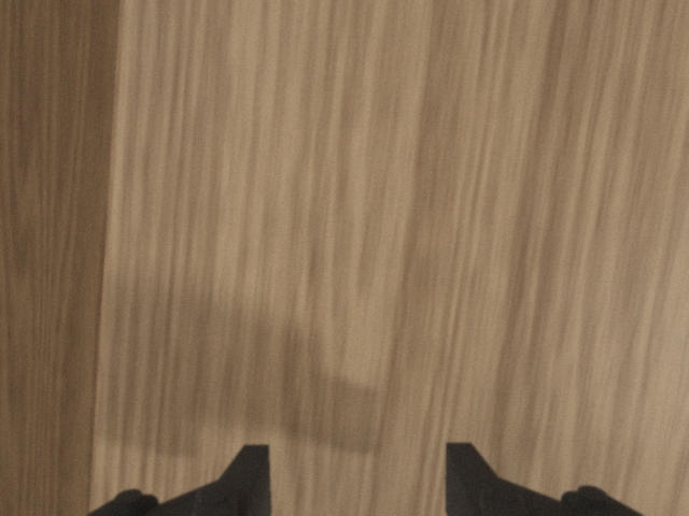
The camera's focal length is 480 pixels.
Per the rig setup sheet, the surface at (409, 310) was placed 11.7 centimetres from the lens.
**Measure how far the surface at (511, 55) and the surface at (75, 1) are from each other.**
99.4 centimetres

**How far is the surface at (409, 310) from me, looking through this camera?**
11.7 centimetres

